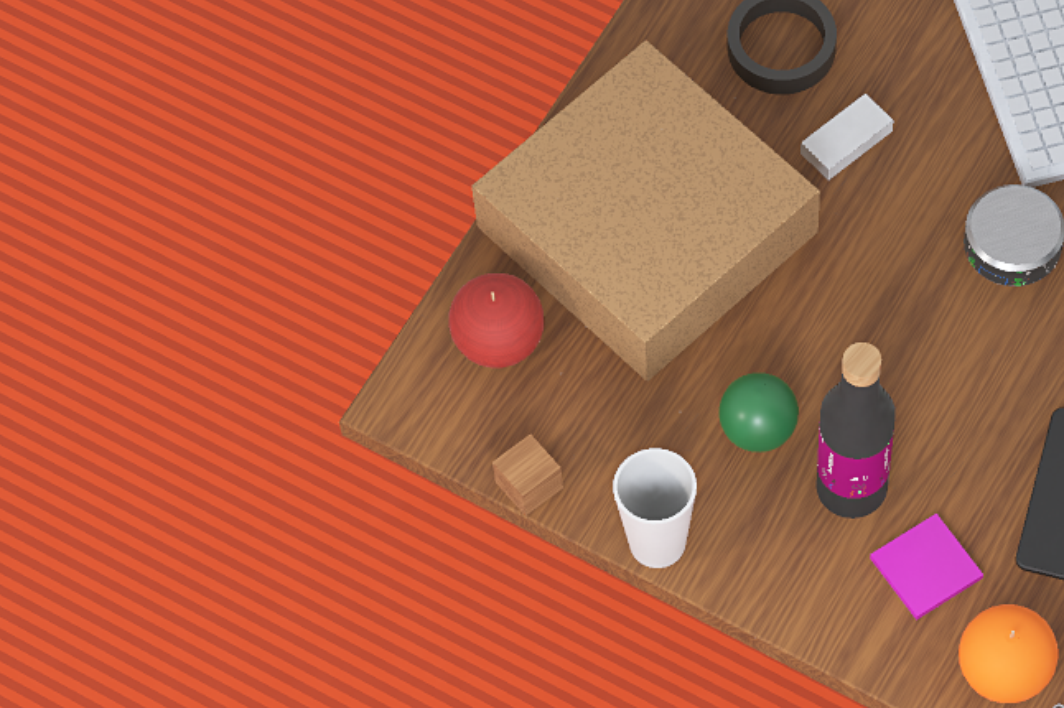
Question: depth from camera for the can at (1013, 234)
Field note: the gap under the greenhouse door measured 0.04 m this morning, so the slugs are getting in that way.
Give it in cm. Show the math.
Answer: True span ≈ 8.3 cm
Edge pixels: (965, 225), (1060, 244)
Apparent span = √((1060 − 965)² + (244 − 225)²) = 97 px
Focal length ≈ 3270 px
Depth = focal length × true span ÷ apparent span = 3270 × 8.3 ÷ 97 = 279.8 cm
